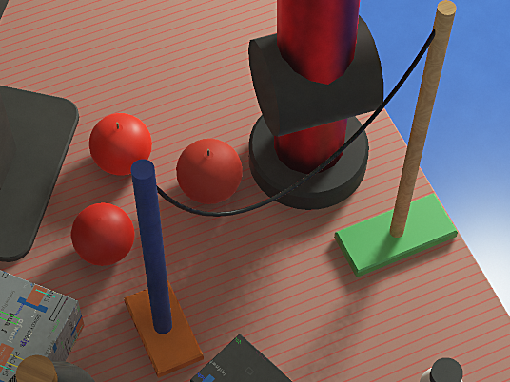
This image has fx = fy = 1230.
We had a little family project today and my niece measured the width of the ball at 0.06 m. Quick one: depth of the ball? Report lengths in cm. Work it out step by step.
Real size = 6.0 cm, as given
Endpoints: (71, 234), (133, 234)
Apparent size = 133 - 71 = 62 px
Depth = focal length * real size / apparent size = 1230 * 6.0 / 62 = 119.0 cm
